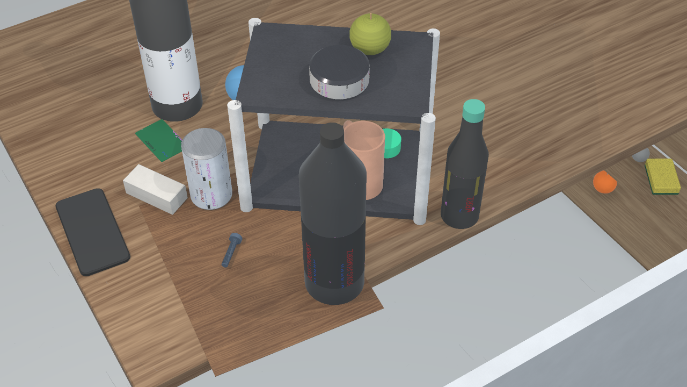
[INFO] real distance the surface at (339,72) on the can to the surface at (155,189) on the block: 0.4 m
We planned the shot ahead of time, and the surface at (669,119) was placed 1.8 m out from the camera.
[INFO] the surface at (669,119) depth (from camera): 1.8 m
